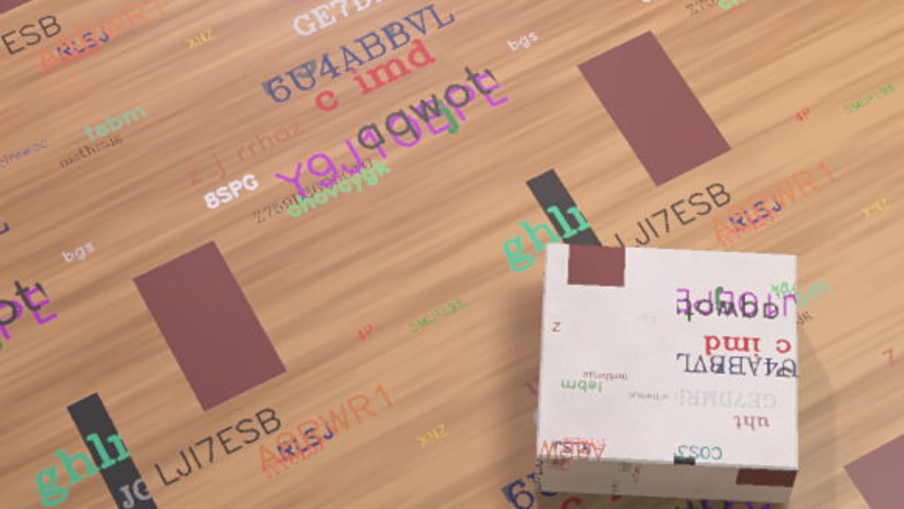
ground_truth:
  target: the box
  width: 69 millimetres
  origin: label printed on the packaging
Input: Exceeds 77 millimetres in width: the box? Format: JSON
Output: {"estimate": false}
